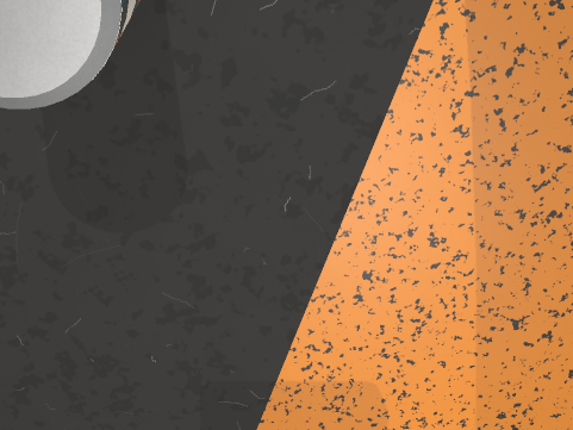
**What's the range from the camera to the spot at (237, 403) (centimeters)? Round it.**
38 centimetres

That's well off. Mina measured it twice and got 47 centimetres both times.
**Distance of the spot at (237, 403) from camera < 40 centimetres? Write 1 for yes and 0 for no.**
0

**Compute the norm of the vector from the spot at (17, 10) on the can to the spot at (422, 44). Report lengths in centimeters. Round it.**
24 centimetres

